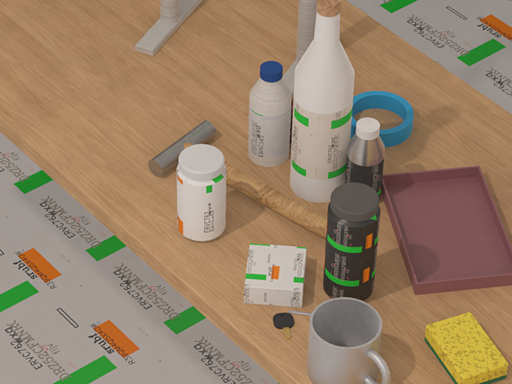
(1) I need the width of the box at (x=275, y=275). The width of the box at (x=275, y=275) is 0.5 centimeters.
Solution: 0.5 centimeters can't be right. It looks like about 7 centimeters.
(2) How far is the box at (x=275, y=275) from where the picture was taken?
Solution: about 229 centimeters
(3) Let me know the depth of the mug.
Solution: about 222 centimeters
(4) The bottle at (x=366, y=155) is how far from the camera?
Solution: about 237 centimeters
